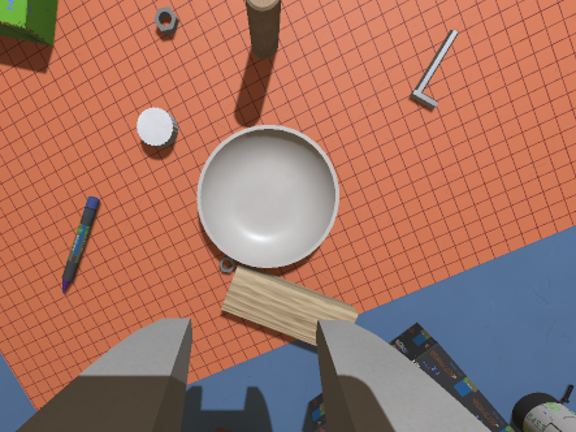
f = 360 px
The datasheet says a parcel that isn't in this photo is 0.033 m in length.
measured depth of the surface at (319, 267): 0.318 m
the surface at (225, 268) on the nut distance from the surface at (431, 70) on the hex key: 0.226 m
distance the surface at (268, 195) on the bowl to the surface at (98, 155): 0.152 m
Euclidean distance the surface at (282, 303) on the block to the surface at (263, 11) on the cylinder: 0.207 m
